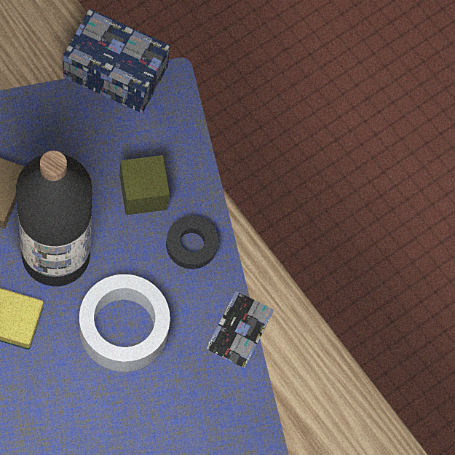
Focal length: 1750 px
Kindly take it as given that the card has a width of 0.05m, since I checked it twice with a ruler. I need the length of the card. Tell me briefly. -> Along its longest axis, the card measures 0.08m.
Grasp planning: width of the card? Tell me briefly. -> Measured across, the card comes to 0.05m.
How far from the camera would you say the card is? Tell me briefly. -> The z-distance from the camera to the card is 2.02m.
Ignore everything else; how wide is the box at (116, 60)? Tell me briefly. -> The span of the box at (116, 60) from edge to edge is 0.12m.
